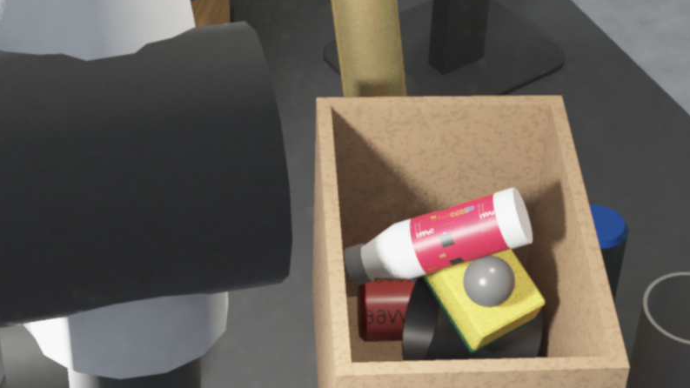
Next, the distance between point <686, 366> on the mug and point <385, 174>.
approximately 293 mm
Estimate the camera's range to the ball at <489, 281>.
approximately 1207 mm
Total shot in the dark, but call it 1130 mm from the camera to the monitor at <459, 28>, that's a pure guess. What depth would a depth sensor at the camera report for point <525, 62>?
approximately 1696 mm
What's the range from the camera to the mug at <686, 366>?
approximately 1297 mm
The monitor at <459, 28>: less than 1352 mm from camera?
no
